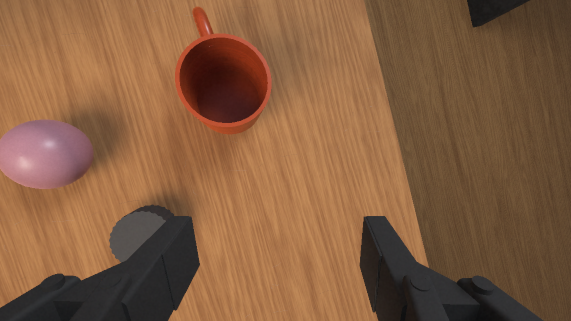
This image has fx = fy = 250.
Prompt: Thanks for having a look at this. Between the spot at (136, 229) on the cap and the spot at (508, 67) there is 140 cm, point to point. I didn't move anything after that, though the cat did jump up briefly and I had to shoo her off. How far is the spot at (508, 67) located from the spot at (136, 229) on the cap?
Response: 140 cm.

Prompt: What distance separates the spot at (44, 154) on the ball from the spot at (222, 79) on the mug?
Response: 12 cm.

